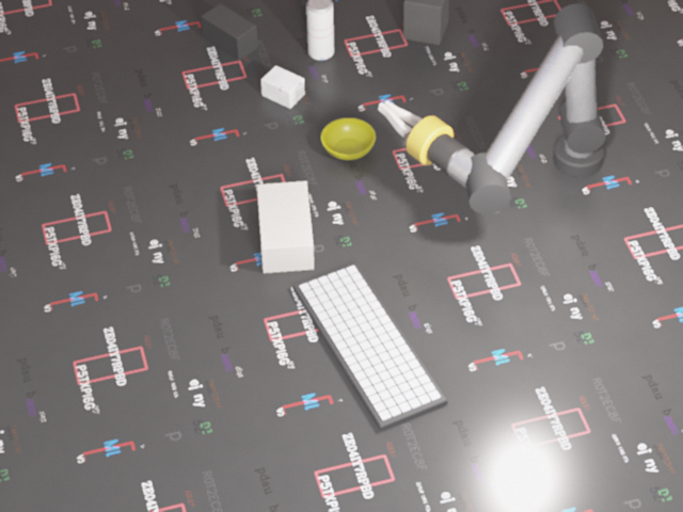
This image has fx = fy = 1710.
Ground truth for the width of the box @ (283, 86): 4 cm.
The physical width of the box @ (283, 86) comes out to 4 cm.
